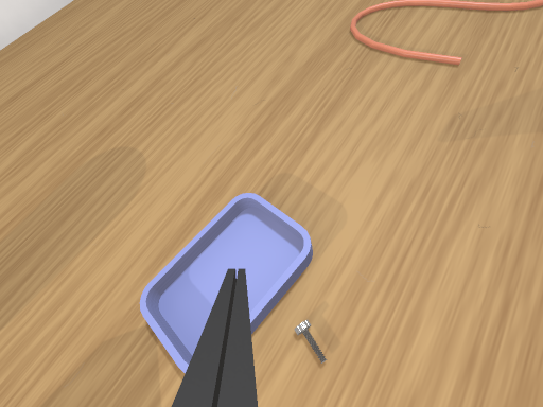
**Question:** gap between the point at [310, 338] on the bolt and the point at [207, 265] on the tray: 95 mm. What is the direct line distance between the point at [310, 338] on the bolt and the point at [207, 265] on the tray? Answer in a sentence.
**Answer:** The 3D distance between the point at [310, 338] on the bolt and the point at [207, 265] on the tray comes to 95 mm.

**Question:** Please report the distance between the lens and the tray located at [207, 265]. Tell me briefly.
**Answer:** The tray located at [207, 265] sits 215 mm from the camera.

